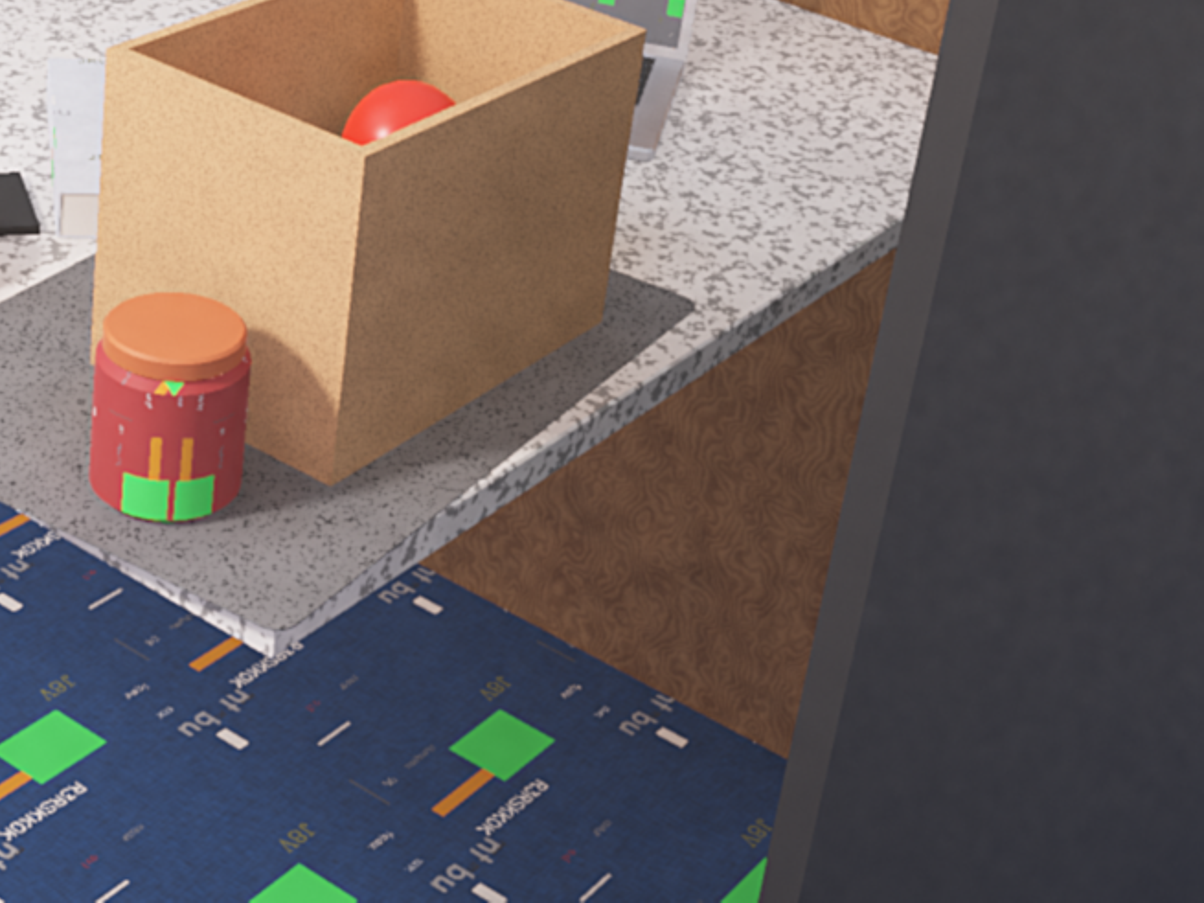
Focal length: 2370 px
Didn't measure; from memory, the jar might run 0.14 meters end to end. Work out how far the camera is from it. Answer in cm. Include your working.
Real size ≈ 13.3 cm
Opposite edges: (165, 522), (176, 292)
Size in the image = √((176 − 165)² + (522 − 292)²) = 230 px
Depth = focal length × real size / size in the image = 2370 × 13.3 / 230 = 137.0 cm
